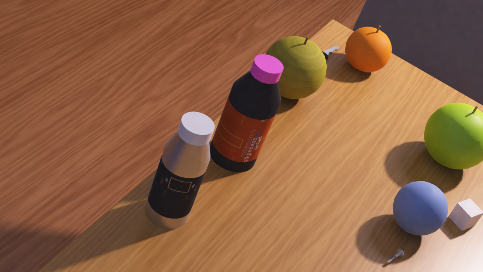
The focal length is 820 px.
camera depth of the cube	891mm
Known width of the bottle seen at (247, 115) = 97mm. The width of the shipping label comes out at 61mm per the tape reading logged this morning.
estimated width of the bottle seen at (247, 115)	97mm
